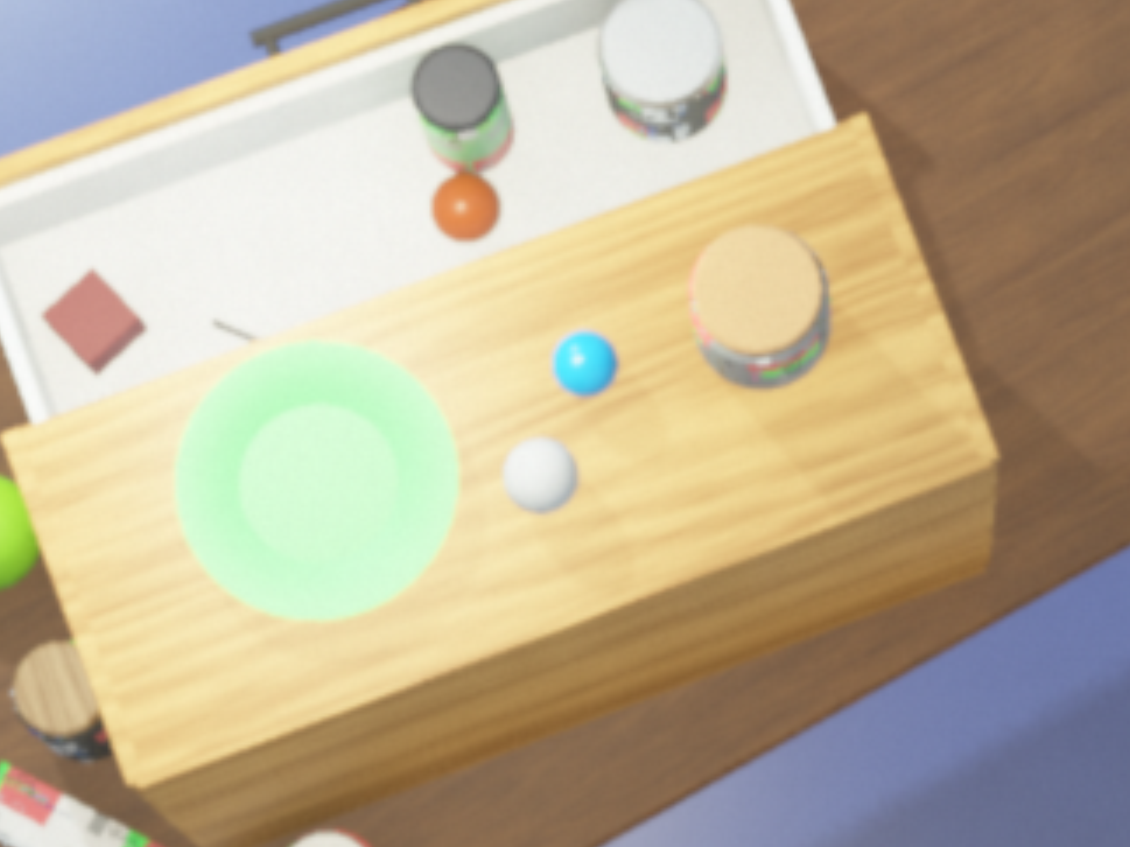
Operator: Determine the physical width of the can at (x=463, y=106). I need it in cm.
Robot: 5 cm
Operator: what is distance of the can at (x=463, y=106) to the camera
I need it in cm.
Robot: 381 cm
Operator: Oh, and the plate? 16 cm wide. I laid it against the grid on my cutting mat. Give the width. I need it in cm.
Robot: 16 cm
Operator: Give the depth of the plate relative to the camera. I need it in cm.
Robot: 380 cm
